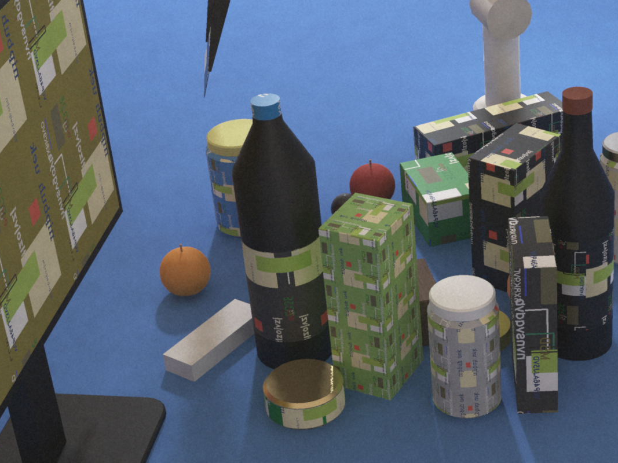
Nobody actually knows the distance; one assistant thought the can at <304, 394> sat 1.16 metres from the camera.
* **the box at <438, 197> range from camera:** 1.72 metres
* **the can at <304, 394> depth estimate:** 1.45 metres
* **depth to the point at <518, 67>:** 1.95 metres
